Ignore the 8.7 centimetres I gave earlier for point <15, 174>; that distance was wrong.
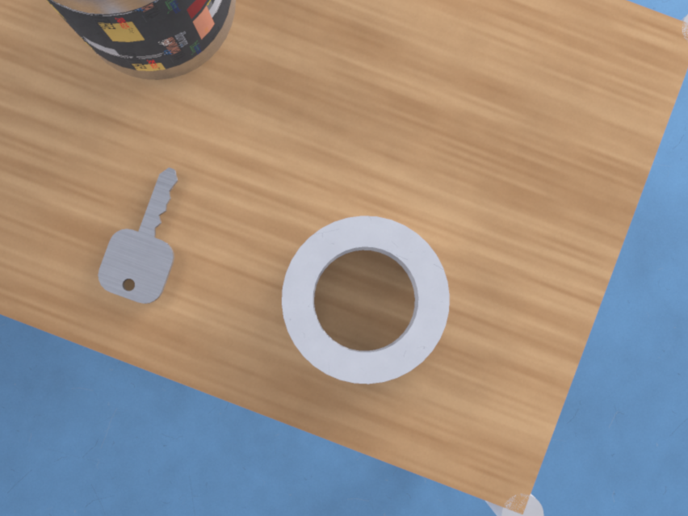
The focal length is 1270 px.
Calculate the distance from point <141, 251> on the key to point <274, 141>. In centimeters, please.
5.5 centimetres
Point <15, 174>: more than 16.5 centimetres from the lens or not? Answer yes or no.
yes
